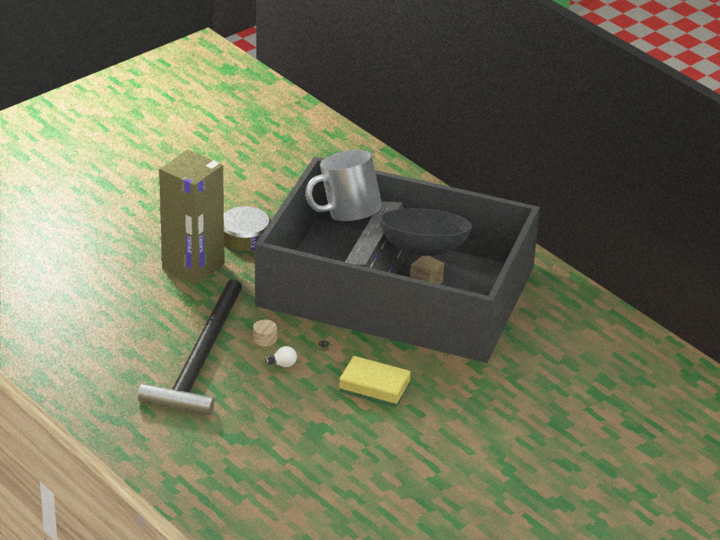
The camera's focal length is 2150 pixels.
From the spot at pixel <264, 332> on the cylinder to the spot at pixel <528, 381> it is 41 centimetres.
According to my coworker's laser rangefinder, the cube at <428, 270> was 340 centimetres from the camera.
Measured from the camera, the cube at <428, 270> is 340 centimetres away.
